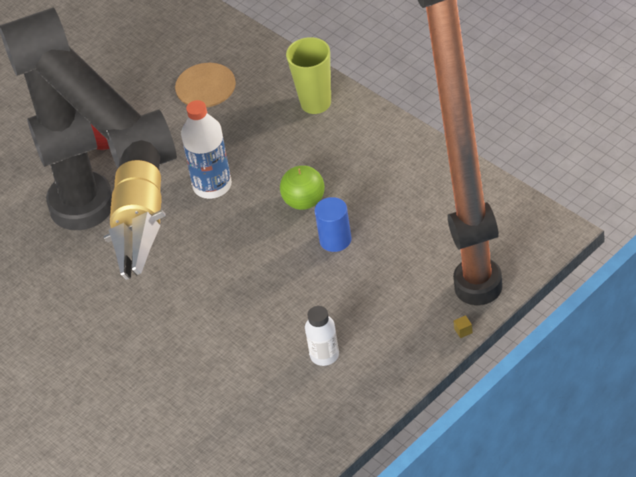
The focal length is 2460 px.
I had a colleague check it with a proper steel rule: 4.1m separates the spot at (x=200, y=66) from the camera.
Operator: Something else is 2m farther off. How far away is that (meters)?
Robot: 6.1
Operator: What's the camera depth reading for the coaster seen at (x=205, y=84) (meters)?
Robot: 4.07
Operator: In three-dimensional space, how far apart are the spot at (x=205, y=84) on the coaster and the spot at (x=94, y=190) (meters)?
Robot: 0.31
